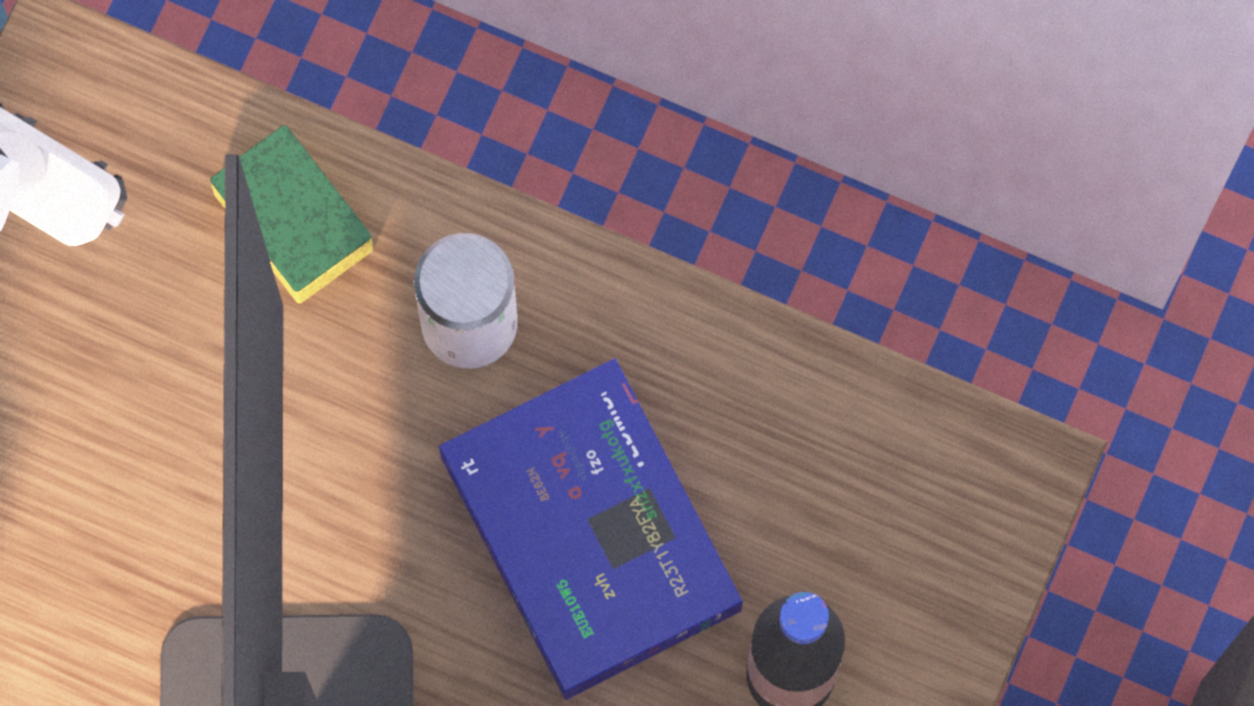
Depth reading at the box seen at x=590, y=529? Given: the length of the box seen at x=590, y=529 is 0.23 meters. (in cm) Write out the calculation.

Real span ≈ 23.0 cm (from the question)
Endpoints: (526, 402), (655, 654)
Apparent span = √((655 - 526)² + (654 - 402)²) = 283 px
Focal length ≈ 4540 px
Distance from the camera = focal length × real span / apparent span = 4540 × 23.0 / 283 = 369.0 cm
